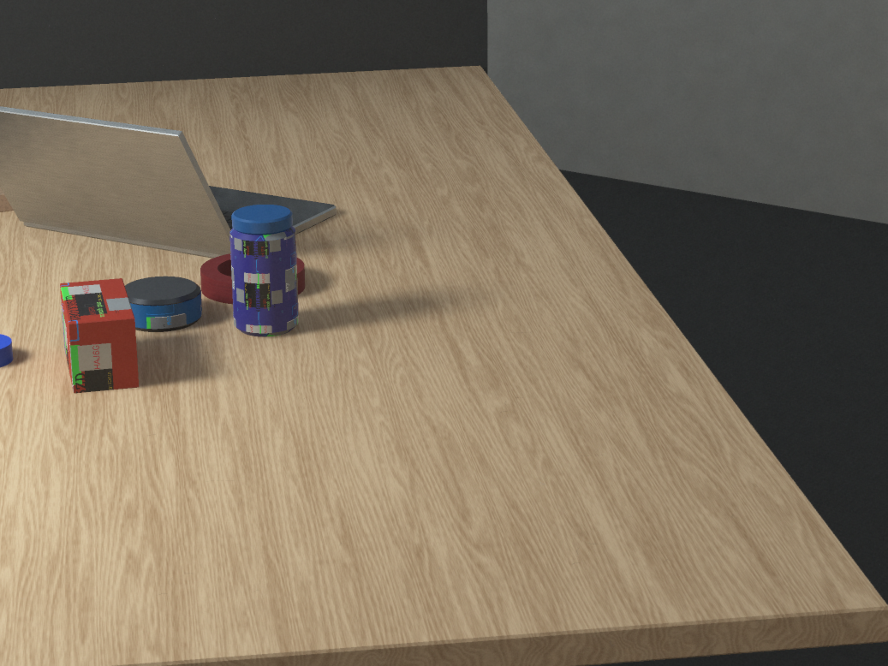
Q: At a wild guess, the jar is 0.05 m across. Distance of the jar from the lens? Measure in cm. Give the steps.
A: Real size ~ 6.6 cm
Endpoints: (231, 272), (296, 269)
Size in the image = sqrt((296 - 231)**2 + (272 - 269)**2) = 65 px
Focal length ~ 2190 px
Depth = focal length * real size / size in the image = 2190 * 6.6 / 65 = 222.4 cm
